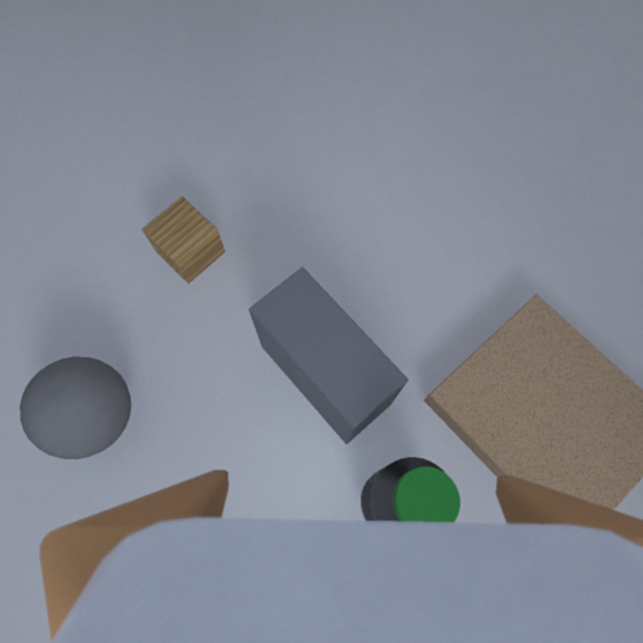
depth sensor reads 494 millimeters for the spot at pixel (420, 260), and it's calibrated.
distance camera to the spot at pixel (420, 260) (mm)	494
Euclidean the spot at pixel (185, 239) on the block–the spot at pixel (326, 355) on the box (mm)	172
